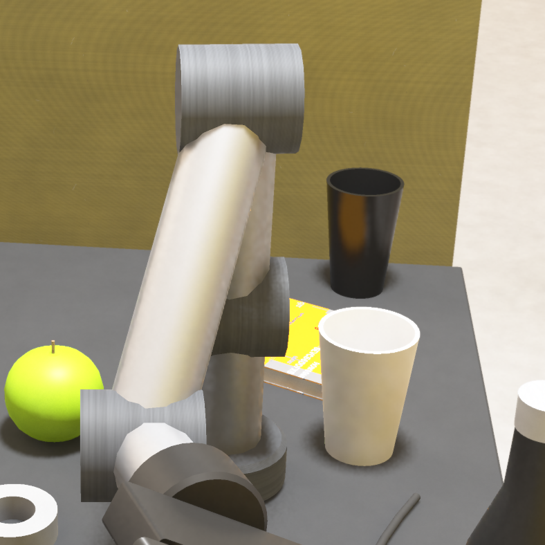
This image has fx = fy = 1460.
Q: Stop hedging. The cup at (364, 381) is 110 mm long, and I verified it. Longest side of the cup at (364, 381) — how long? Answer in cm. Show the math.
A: Actual size ≈ 11.0 cm (as stated)
There's nothing to calculate: the length is 11.0 cm.
